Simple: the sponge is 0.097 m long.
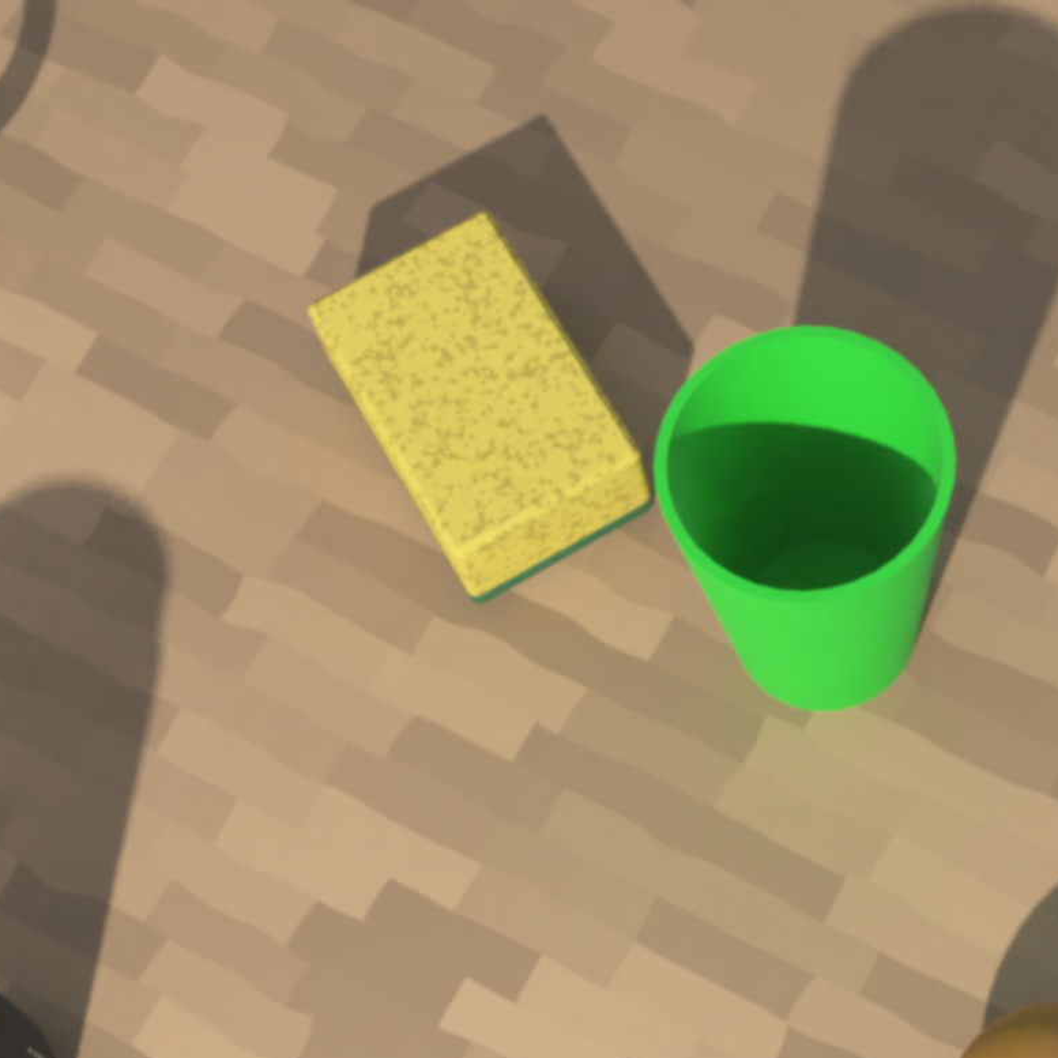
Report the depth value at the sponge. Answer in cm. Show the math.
True size ≈ 9.7 cm, as given
Opposite edges: (396, 257), (572, 554)
Apparent size = √((572 − 396)² + (554 − 257)²) = 345 px
Focal length ≈ 3060 px
Depth = focal length × true size / apparent size = 3060 × 9.7 / 345 = 86.0 cm
